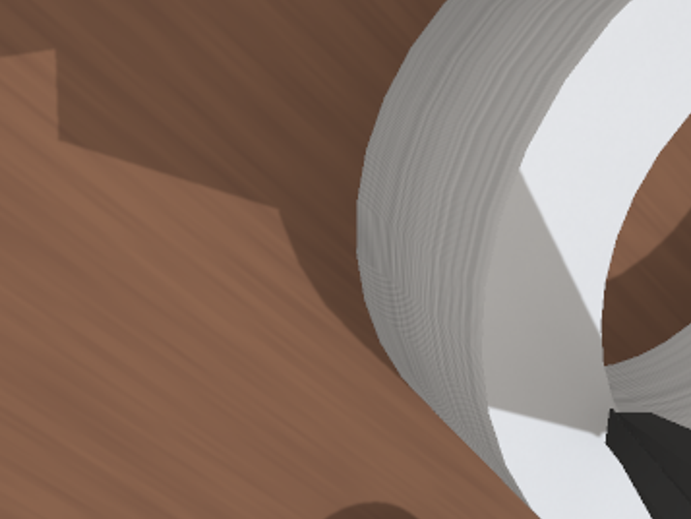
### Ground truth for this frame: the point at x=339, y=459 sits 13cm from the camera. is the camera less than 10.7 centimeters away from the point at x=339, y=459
nope

